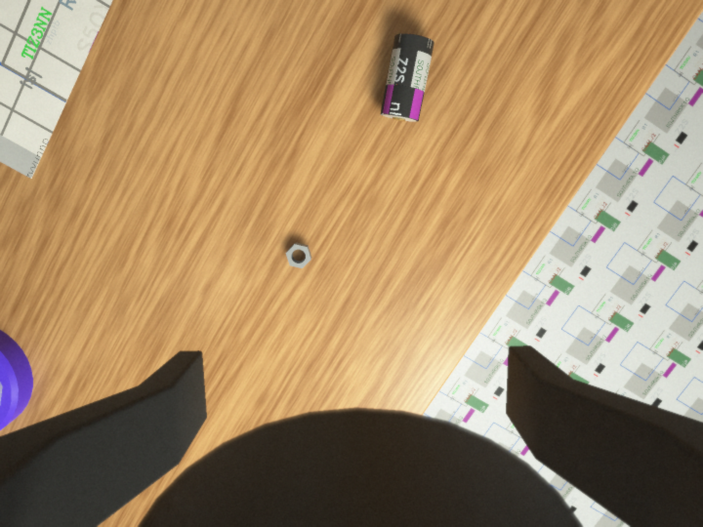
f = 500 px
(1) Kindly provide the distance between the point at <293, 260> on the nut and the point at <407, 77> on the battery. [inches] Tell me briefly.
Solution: Close to 5.7 inches.
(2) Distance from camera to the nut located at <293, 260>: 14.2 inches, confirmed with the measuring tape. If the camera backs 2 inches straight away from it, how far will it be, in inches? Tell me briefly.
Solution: That comes to 16.2 inches.
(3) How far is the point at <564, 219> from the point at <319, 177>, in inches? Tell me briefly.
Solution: It comes to 30.1 inches.
